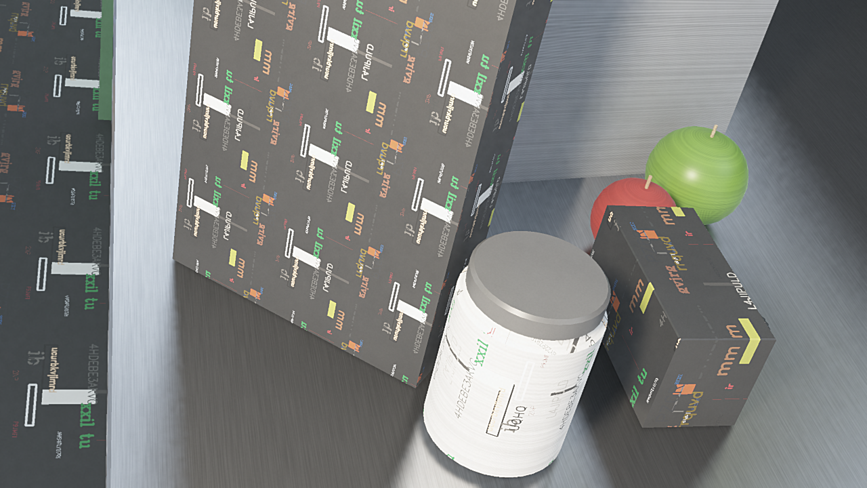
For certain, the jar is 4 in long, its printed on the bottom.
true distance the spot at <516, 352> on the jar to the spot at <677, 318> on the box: 3.9 in
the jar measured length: 4 in
